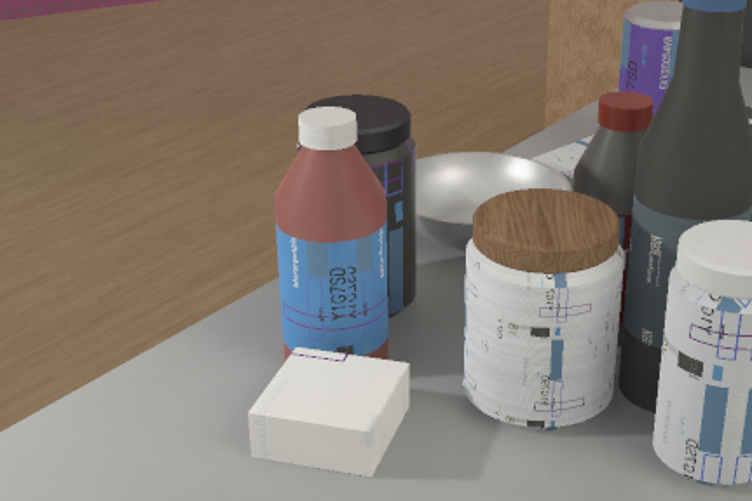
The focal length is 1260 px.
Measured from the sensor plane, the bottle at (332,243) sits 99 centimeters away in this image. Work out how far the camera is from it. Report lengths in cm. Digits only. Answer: 99
